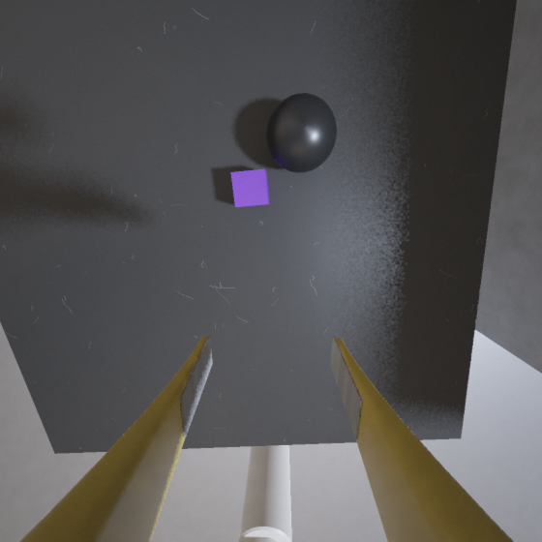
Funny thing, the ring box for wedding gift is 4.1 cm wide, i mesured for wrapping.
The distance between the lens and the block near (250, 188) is 25.5 cm.
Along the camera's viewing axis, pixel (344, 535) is 139.1 cm out.
